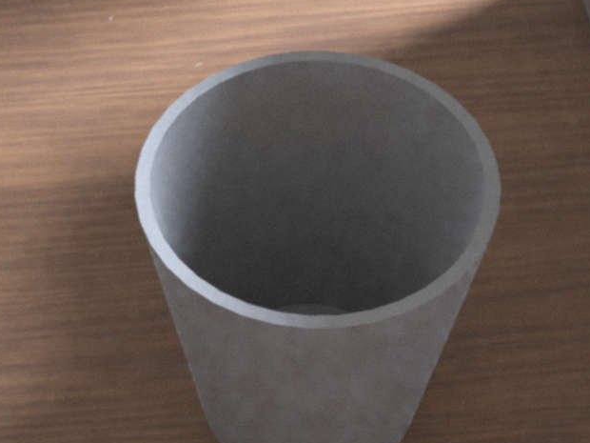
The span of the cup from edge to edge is 7.2cm.
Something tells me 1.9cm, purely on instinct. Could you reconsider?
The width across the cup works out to 7.2cm.
